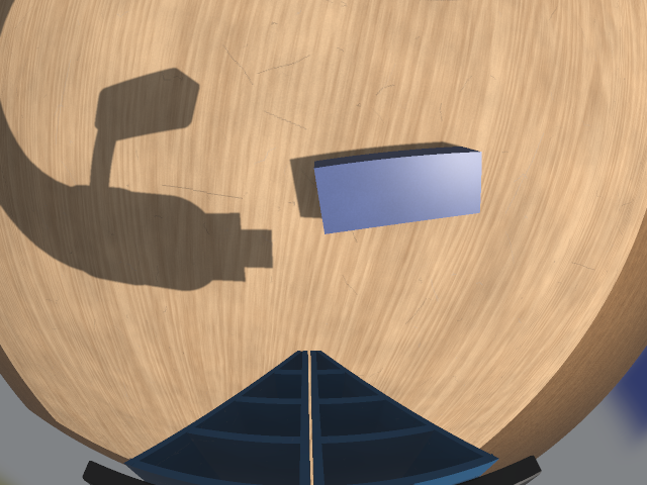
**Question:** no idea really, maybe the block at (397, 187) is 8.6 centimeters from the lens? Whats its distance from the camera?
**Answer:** 11.9 centimeters

